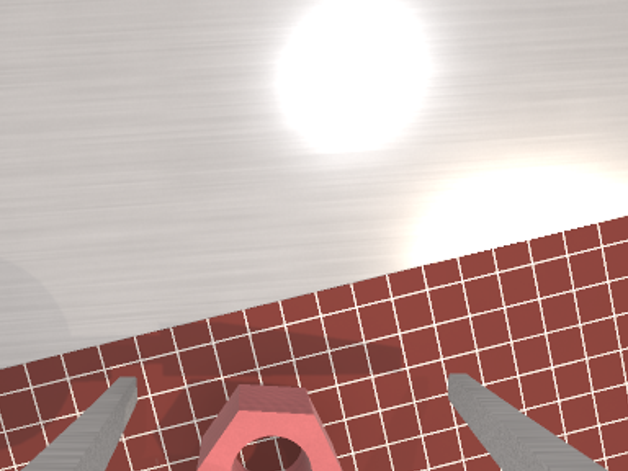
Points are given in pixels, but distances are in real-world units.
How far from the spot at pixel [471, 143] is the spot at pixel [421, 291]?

Estimated: 0.052 m.

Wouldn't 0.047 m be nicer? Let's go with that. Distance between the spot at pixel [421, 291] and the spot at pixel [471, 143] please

Roughly 0.052 m in a straight line.

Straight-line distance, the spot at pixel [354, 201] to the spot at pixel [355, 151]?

I get 0.017 m.

